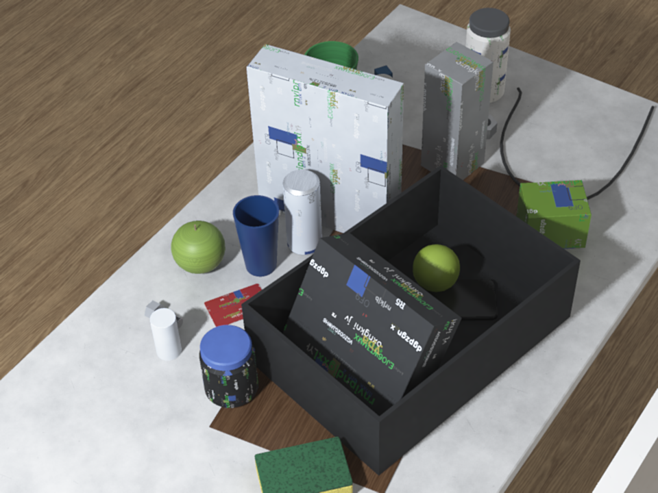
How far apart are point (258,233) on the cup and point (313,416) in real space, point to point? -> 28 centimetres
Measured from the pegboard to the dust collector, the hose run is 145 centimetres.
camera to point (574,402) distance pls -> 247 centimetres
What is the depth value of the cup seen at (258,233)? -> 175 centimetres
